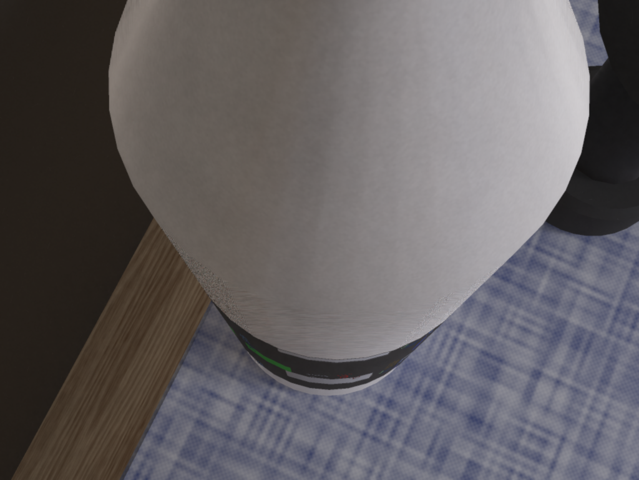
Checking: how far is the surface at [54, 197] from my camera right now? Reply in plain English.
Roughly 0.719 meters from the viewpoint.
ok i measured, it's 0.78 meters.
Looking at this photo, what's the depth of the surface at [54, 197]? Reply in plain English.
Based on your figure, 0.78 meters.
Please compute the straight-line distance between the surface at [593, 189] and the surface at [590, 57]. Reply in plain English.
I get 0.097 meters.
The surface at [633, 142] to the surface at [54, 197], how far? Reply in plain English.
Straight line: 0.588 meters.
